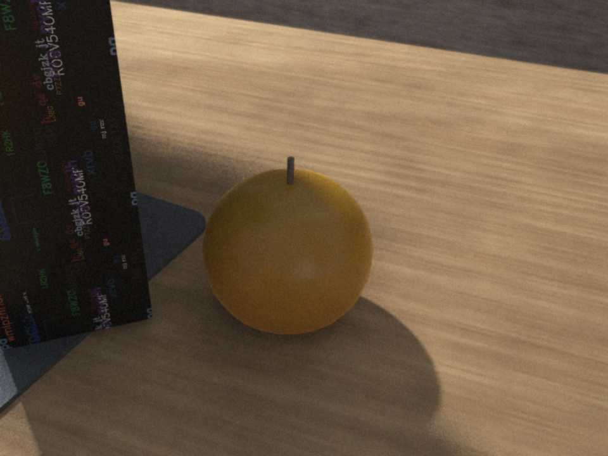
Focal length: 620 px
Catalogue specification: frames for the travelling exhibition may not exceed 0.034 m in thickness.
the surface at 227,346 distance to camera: 0.241 m
